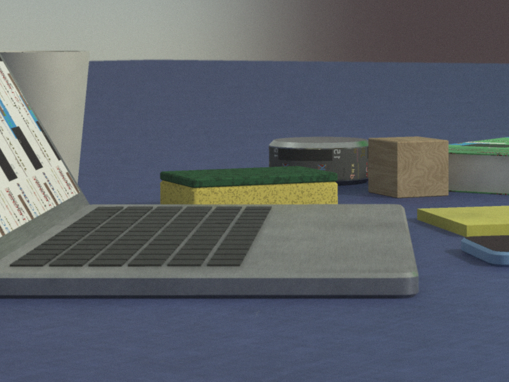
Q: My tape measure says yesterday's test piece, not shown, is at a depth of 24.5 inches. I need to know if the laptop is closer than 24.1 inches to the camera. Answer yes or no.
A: No.
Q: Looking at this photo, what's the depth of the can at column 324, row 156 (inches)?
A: 52 inches.
